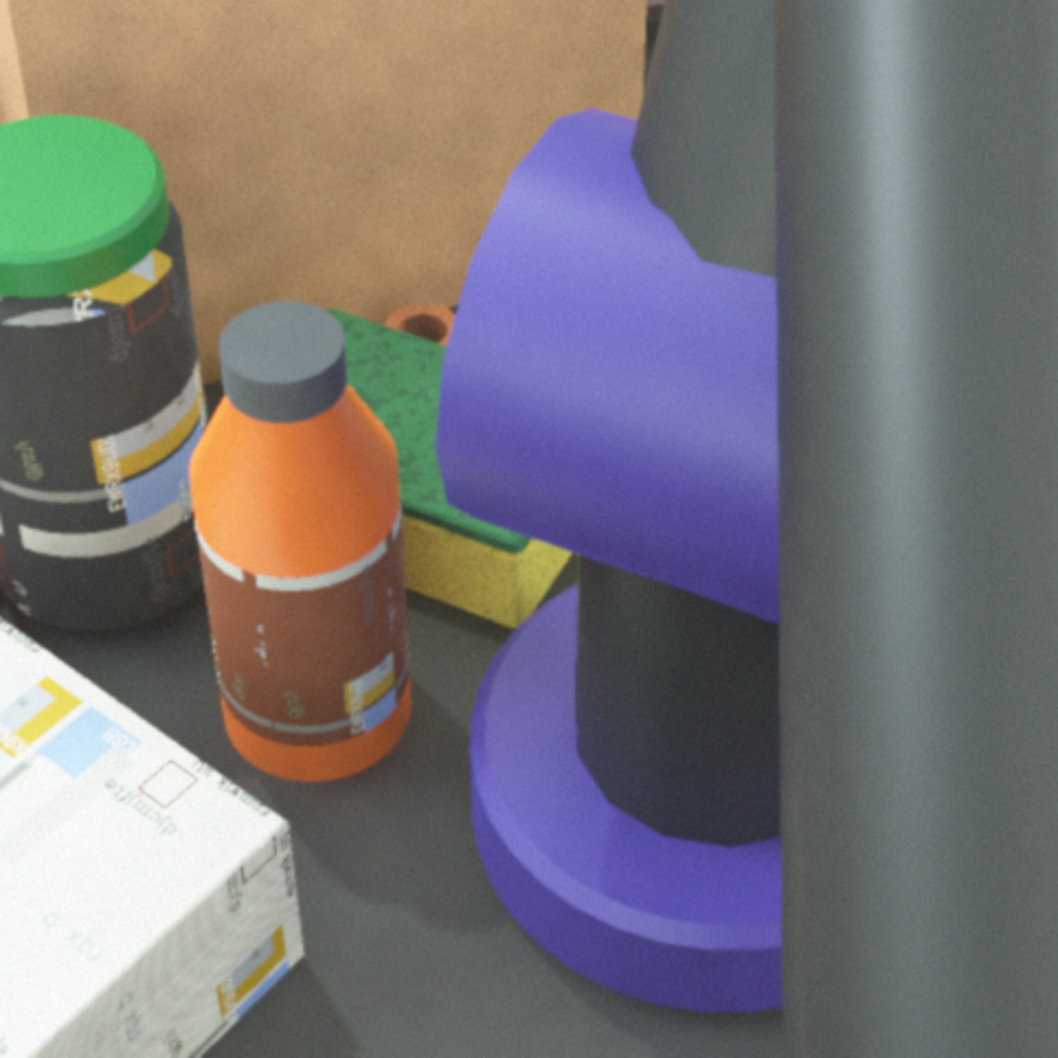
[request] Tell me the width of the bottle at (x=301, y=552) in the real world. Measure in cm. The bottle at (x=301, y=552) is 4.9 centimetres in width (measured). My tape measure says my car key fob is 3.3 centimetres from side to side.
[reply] 4.9 centimetres
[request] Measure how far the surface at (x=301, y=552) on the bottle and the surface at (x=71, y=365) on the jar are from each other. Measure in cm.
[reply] approximately 8 centimetres
